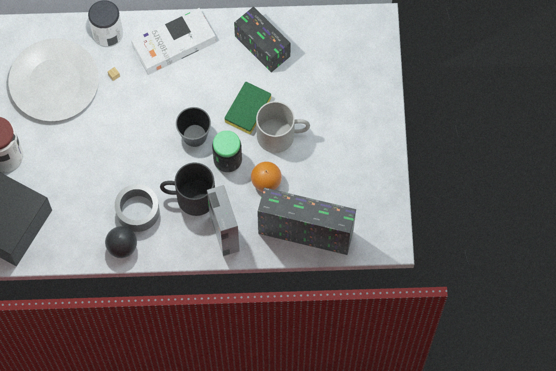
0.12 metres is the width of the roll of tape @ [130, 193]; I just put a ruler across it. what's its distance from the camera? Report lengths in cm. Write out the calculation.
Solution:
True size ≈ 12.0 cm (given)
Edges: (115, 212), (158, 203)
Size in pixels = √((158 - 115)² + (212 - 203)²) = 44 px
Focal length ≈ 1680 px
Depth = focal length · true size / size in pixels = 1680 · 12.0 / 44 = 458.2 cm
